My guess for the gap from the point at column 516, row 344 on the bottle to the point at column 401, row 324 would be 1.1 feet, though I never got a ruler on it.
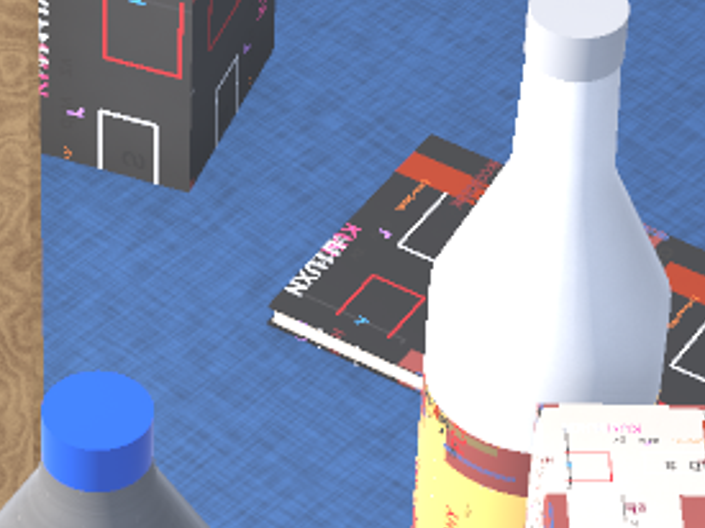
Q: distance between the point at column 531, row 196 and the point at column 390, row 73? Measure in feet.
1.4
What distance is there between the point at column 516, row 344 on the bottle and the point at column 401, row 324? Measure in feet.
0.9
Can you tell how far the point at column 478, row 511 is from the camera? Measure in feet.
4.5
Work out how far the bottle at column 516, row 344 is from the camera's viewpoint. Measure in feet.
4.3
